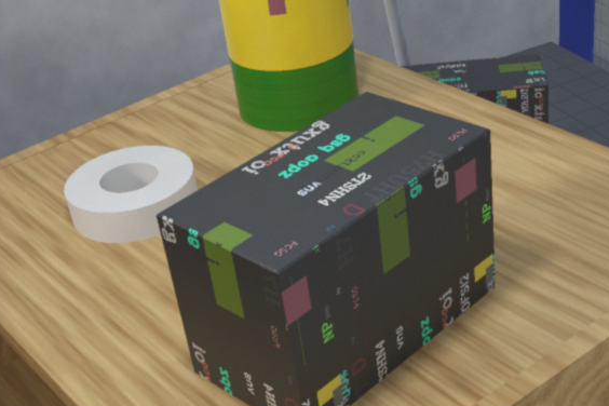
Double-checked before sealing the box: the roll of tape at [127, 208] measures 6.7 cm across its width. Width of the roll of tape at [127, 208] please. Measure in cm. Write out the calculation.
Actual size = 6.7 cm (your figure)
So the width is 6.7 cm.
